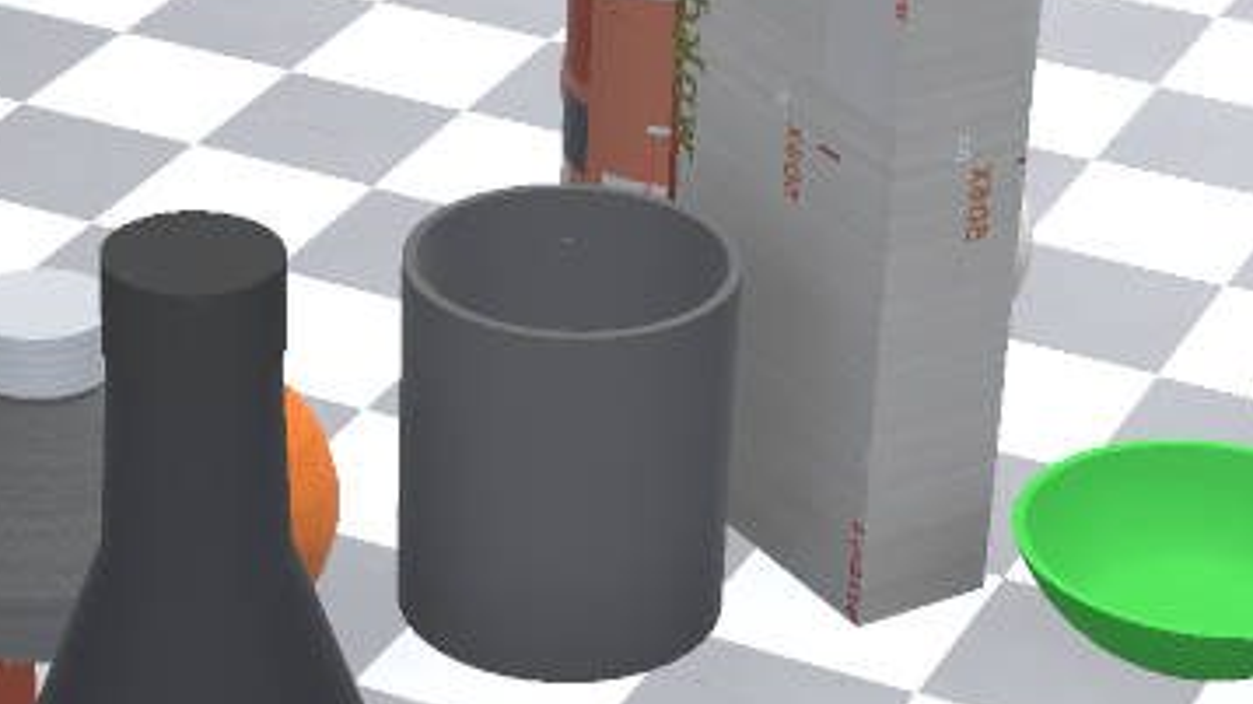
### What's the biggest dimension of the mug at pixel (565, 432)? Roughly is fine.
I'd say 12 centimeters.

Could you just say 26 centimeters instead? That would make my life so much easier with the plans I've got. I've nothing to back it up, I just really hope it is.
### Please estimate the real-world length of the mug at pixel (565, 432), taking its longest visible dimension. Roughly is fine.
I'd put the mug at pixel (565, 432) at 12 centimeters.

